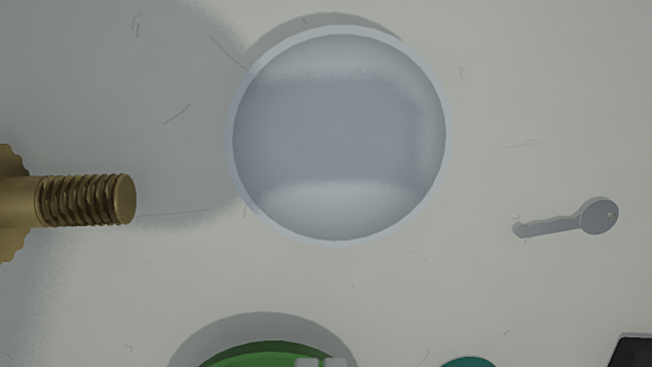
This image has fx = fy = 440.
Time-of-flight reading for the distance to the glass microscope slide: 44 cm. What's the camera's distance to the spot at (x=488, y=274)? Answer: 21.9 cm.
